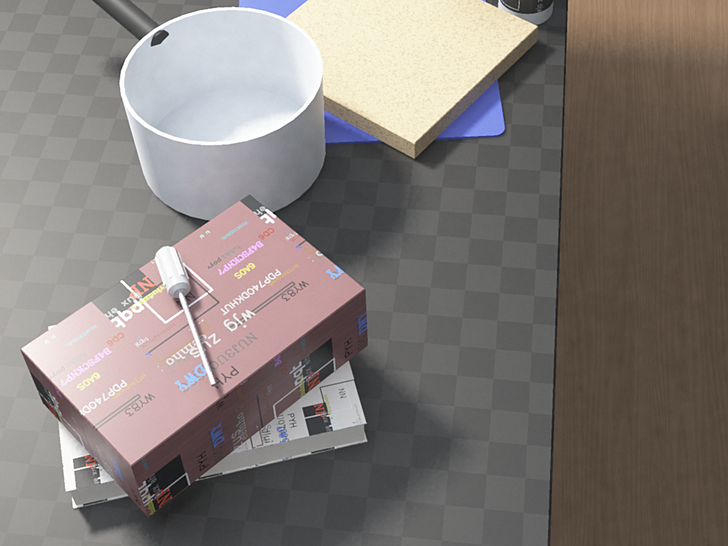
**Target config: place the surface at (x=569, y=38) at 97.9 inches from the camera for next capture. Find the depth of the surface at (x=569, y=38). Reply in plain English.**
The z-distance from the camera to the surface at (x=569, y=38) is 88.2 inches.

